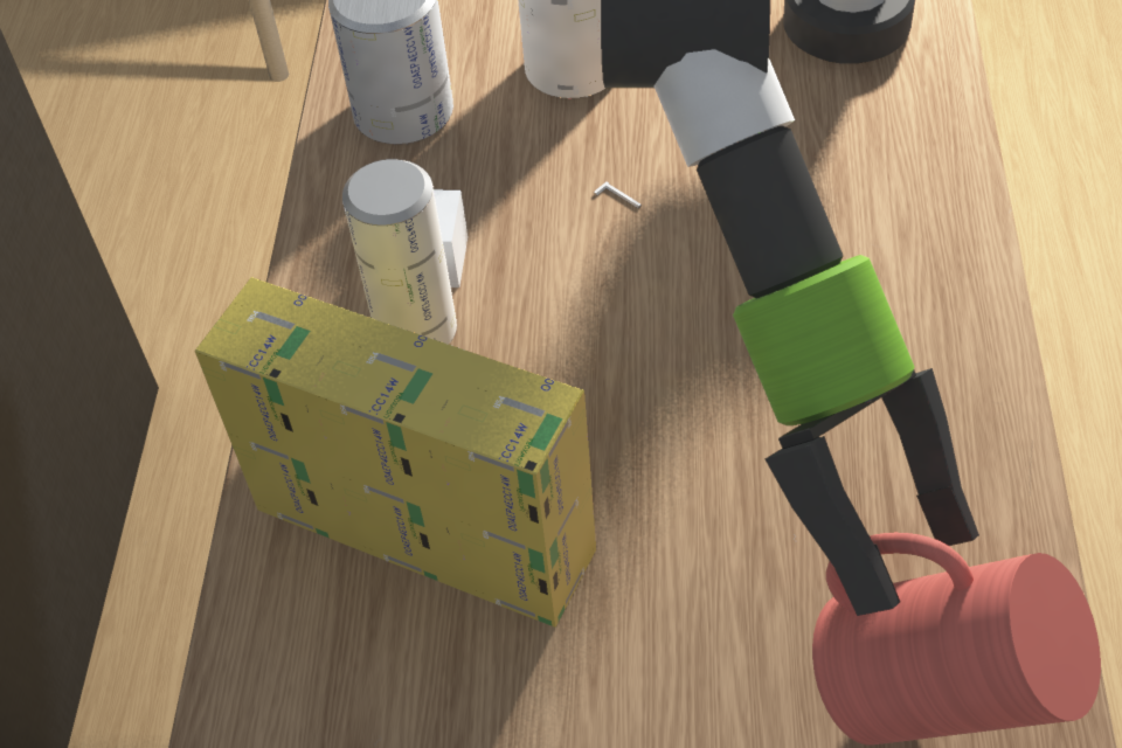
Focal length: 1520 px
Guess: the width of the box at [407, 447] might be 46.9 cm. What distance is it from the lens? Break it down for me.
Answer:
Real size ~ 22.9 cm
Endpoints: (198, 362), (593, 518)
Apparent size = sqrt((593 - 198)**2 + (518 - 362)**2) = 425 px
Distance from the camera = focal length * real size / apparent size = 1520 * 22.9 / 425 = 81.9 cm
